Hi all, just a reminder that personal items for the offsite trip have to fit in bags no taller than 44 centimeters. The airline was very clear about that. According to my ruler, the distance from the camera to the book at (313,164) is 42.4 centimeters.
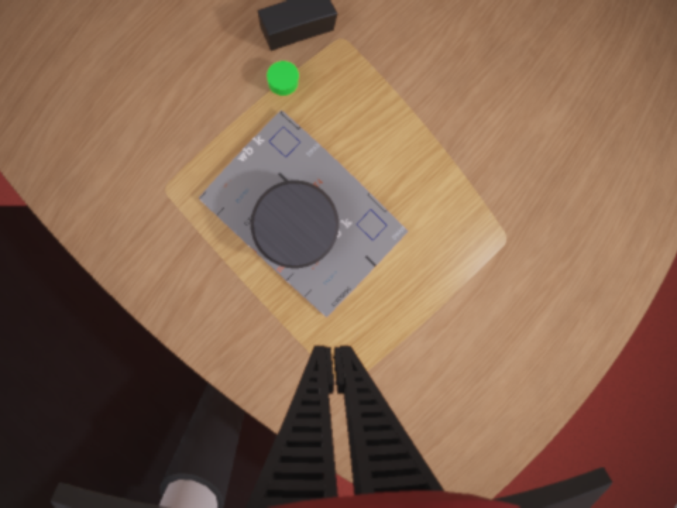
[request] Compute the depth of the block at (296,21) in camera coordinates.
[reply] About 36.6 centimeters.
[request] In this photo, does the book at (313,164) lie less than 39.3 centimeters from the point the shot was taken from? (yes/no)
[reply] No.
